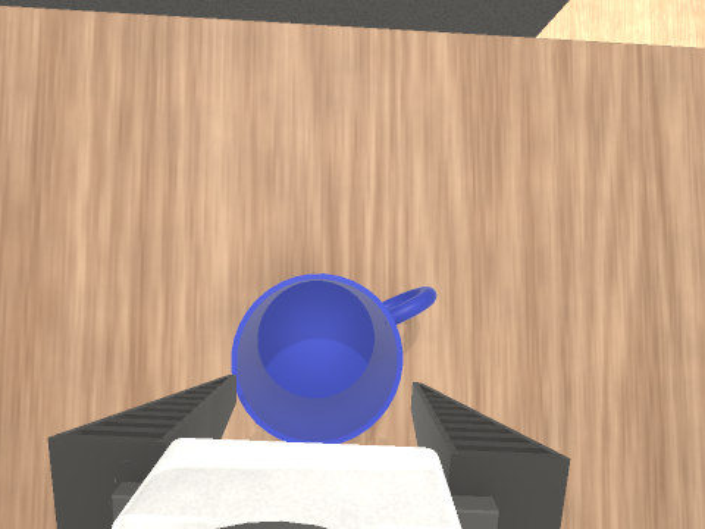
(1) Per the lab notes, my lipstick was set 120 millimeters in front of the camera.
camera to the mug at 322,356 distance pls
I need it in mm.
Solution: ~293 millimeters
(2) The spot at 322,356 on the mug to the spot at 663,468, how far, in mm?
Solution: ~282 millimeters
